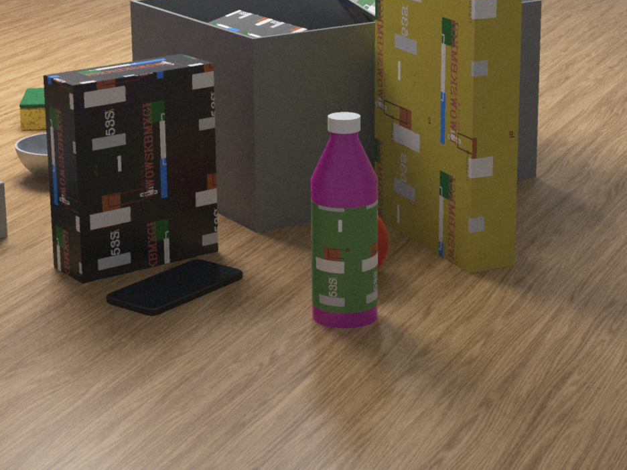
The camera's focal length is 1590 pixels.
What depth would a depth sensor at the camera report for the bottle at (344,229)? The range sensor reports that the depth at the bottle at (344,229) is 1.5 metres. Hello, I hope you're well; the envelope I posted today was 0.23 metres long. 1.5 metres
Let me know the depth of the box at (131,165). 1.67 metres
